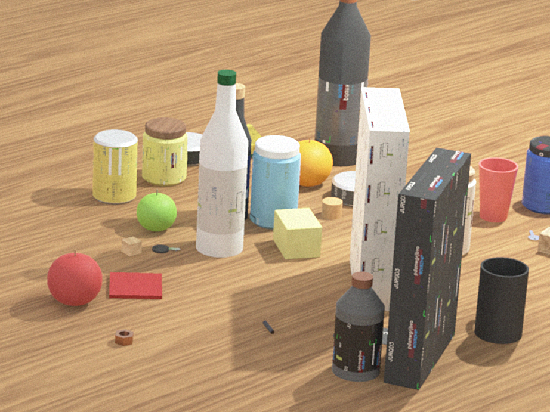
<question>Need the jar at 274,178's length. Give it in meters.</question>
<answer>0.15</answer>
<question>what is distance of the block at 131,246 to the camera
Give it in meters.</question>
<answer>3.43</answer>
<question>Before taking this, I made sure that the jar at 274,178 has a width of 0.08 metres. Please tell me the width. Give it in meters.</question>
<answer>0.08</answer>
